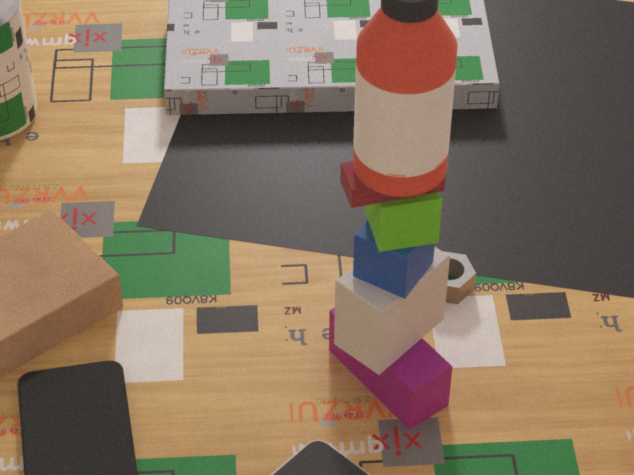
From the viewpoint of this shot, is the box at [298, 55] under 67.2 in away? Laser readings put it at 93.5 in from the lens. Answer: No.
